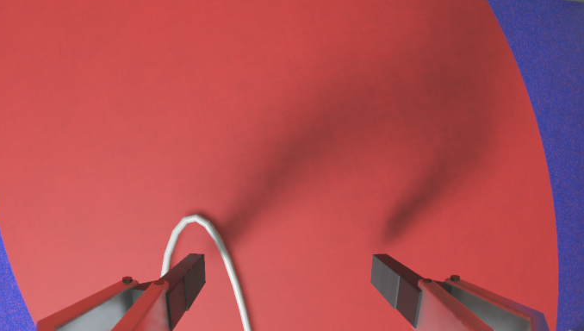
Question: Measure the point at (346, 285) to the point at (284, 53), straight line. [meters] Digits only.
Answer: 0.168

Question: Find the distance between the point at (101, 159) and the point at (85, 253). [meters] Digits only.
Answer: 0.072

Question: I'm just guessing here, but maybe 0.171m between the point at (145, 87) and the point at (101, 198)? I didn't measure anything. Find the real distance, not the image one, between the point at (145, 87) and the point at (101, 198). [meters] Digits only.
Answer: 0.085

